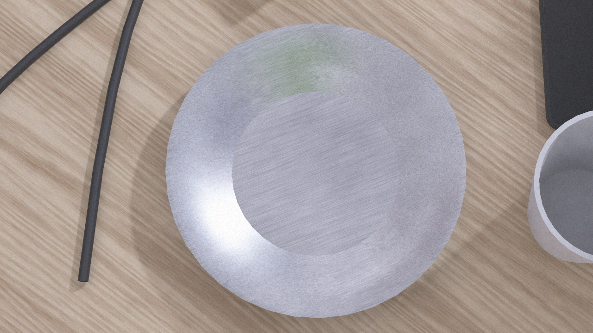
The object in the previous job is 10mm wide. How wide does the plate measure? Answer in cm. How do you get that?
Distance from the camera ≈ 80.9 cm
Edges: (182, 237), (449, 104)
Size in the image = √((449 - 182)² + (237 - 104)²) = 298 px
Focal length ≈ 1310 px
Physical size = distance from the camera · size in the image / focal length = 80.9 · 298 / 1310 = 18.4 cm
